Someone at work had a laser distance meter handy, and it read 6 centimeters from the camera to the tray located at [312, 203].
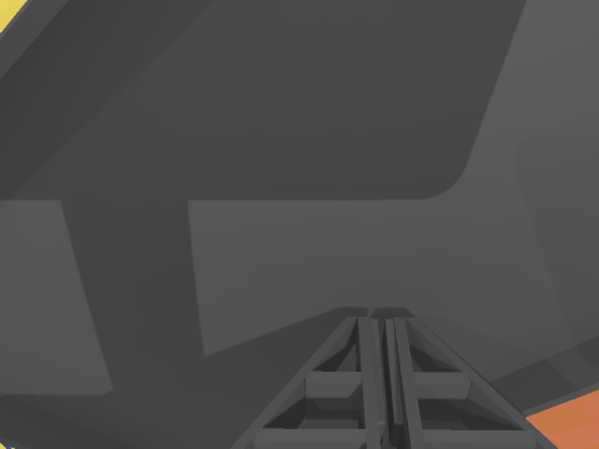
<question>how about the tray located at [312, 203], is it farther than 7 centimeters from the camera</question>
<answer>no</answer>
